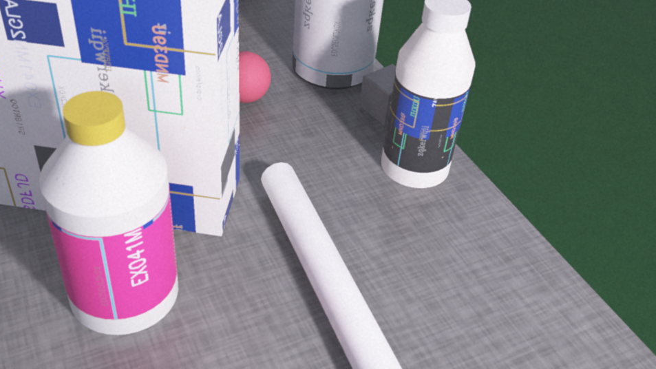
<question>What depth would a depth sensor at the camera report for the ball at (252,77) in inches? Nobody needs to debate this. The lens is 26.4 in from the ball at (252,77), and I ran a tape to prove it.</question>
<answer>26.4</answer>
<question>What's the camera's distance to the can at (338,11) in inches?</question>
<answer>26.2</answer>
